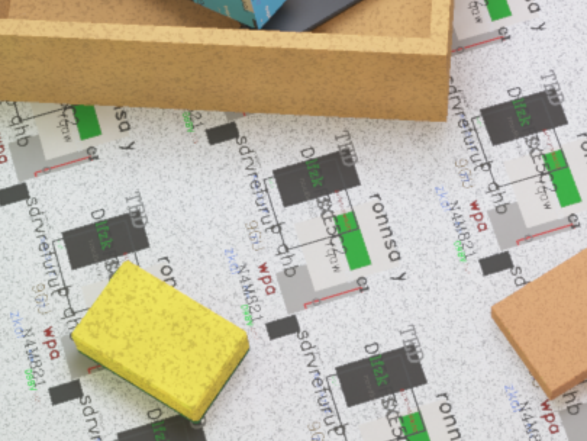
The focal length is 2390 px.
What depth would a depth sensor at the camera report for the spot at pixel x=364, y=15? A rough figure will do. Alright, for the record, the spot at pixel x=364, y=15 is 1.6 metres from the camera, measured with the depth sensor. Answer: 1.6 metres
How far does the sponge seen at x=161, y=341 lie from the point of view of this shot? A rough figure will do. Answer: 1.5 metres
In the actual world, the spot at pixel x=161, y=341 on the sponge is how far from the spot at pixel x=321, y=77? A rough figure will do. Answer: 0.2 metres
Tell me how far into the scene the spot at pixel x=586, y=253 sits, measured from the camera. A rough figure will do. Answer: 1.5 metres
